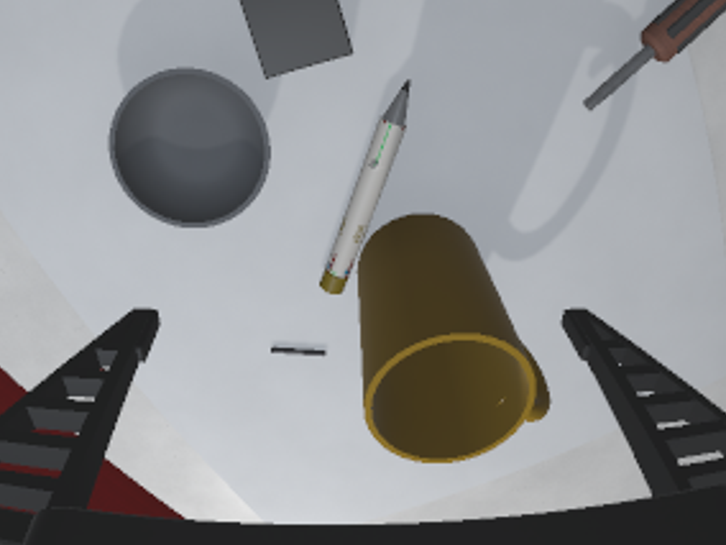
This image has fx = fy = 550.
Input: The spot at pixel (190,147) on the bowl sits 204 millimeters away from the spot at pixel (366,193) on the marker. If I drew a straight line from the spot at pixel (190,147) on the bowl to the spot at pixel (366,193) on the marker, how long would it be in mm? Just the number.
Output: 204
